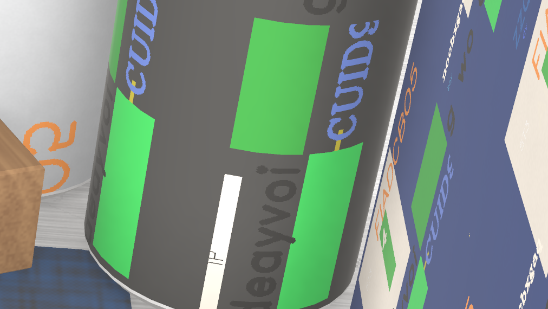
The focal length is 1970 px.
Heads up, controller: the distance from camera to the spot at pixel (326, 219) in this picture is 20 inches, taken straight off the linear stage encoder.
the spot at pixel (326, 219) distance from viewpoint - 20 inches
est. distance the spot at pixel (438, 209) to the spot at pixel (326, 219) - 3 inches
